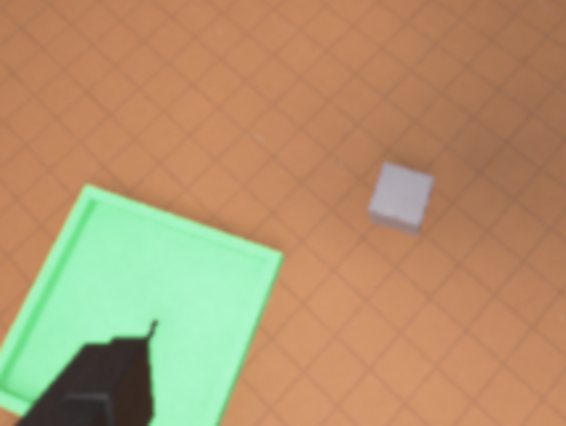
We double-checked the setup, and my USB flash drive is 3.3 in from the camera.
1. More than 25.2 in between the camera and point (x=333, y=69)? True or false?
false
